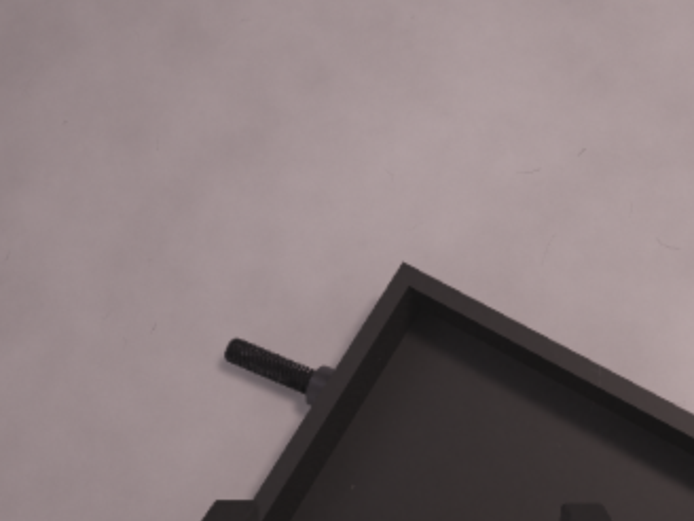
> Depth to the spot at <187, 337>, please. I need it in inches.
13.3 inches
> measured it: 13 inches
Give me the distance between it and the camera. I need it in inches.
13 inches
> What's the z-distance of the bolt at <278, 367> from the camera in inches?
11.7 inches
